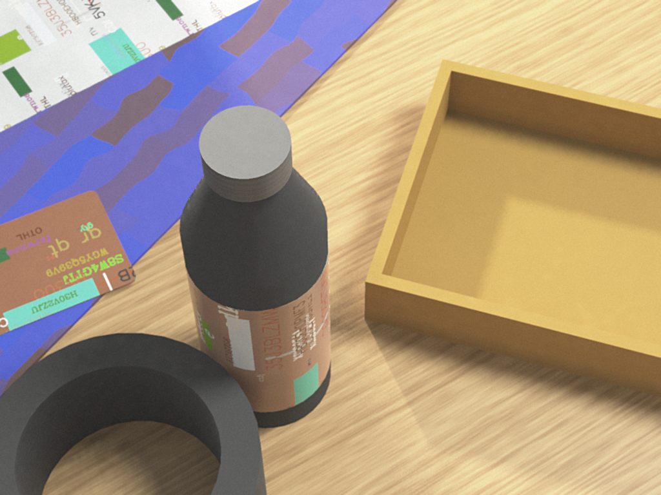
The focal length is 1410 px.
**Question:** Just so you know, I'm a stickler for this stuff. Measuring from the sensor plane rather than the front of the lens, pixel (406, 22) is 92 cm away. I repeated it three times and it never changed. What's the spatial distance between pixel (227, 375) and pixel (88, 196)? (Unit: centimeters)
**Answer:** 19

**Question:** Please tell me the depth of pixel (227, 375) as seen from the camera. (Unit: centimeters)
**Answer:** 71

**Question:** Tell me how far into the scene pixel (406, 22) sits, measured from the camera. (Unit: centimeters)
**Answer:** 92

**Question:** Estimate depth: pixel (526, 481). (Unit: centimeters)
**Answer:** 74

